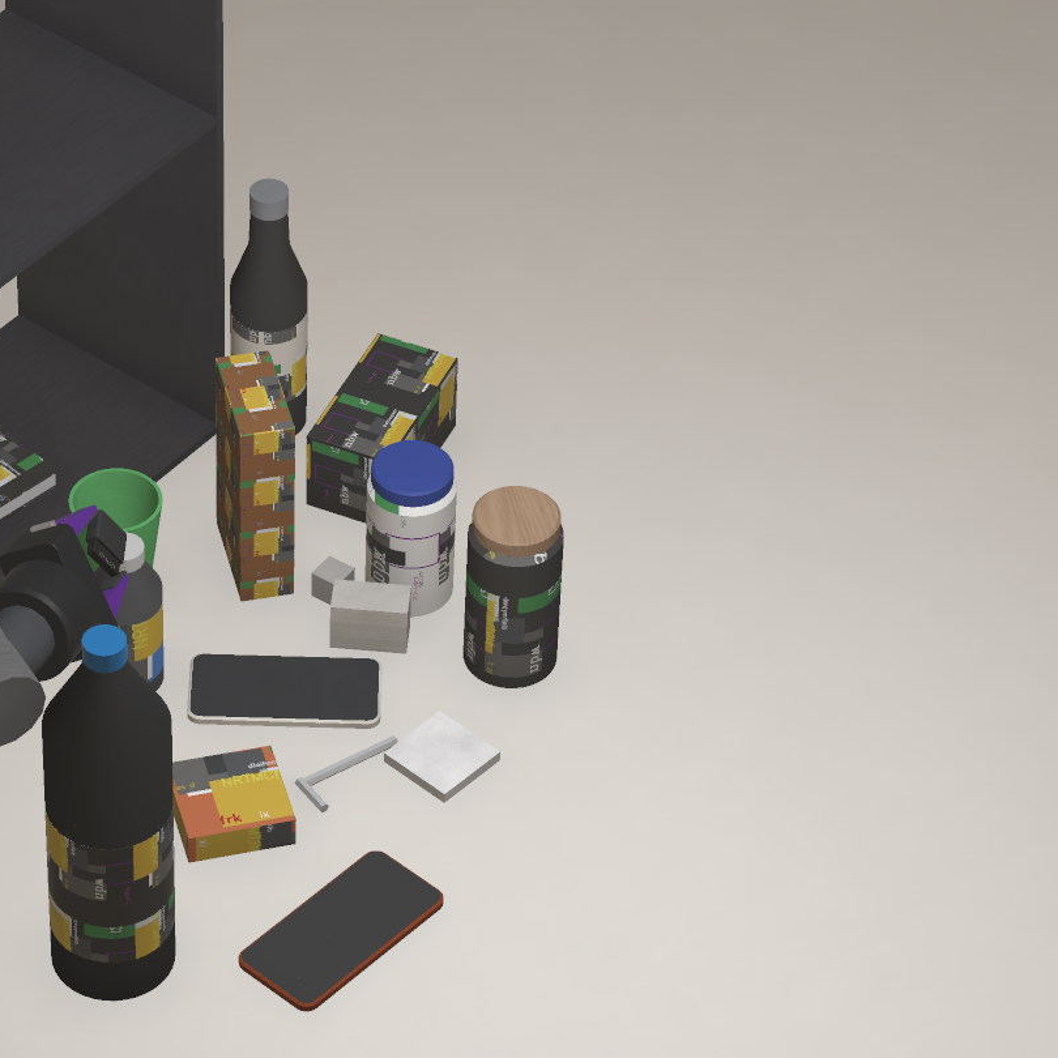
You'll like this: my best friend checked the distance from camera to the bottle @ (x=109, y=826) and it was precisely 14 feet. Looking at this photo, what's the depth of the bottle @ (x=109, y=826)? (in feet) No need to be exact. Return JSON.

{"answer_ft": 14}

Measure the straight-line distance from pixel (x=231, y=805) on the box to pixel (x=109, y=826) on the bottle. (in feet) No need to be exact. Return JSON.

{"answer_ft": 1}

